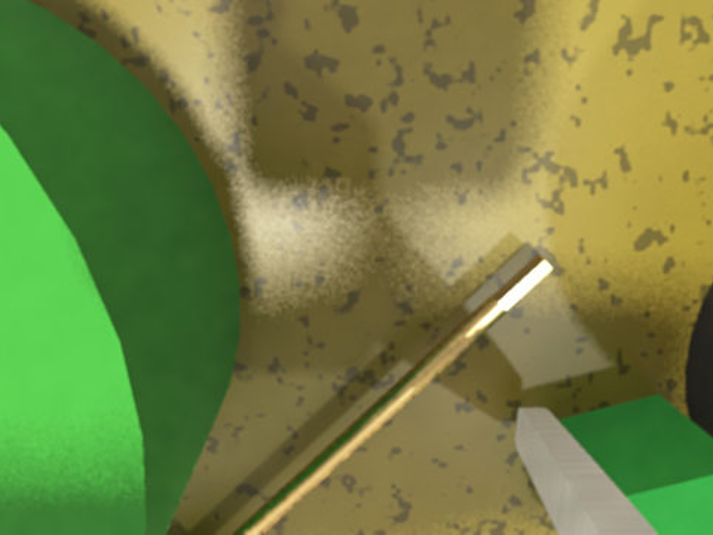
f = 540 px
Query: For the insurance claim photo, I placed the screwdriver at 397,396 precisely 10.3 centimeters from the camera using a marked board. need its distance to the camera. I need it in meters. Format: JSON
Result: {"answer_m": 0.103}
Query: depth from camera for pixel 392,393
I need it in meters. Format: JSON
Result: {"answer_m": 0.104}
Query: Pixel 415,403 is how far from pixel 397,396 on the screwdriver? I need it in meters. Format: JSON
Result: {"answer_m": 0.014}
